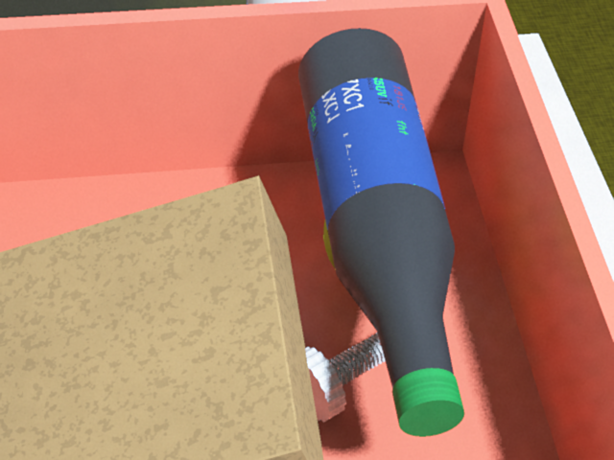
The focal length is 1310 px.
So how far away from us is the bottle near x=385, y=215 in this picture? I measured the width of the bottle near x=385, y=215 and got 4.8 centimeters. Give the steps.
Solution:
Real span = 4.8 cm, as given
Edge pixels: (331, 246), (446, 218)
Span in the image = √((446 − 331)² + (246 − 218)²) = 118 px
Depth = focal length × real span / span in the image = 1310 × 4.8 / 118 = 53.3 cm
